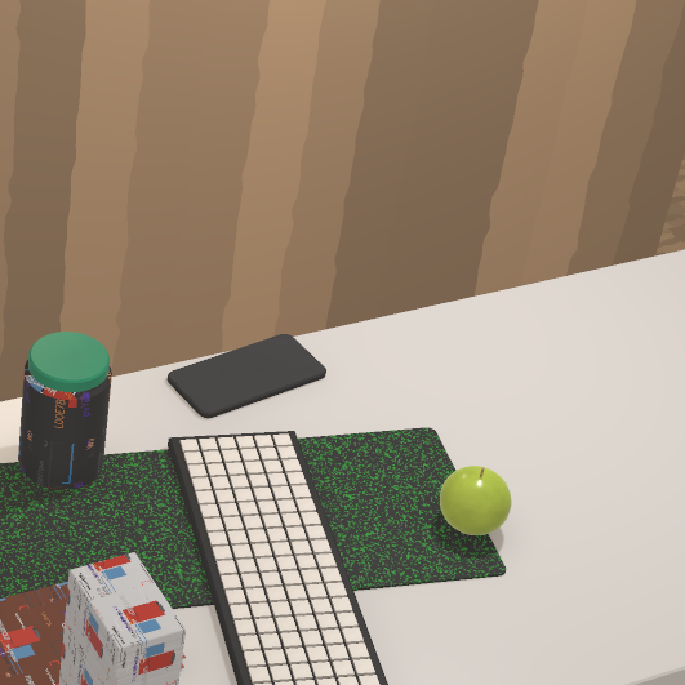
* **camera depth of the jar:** 196 centimetres
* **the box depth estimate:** 165 centimetres
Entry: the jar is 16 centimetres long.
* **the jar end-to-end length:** 16 centimetres
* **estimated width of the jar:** 8 centimetres
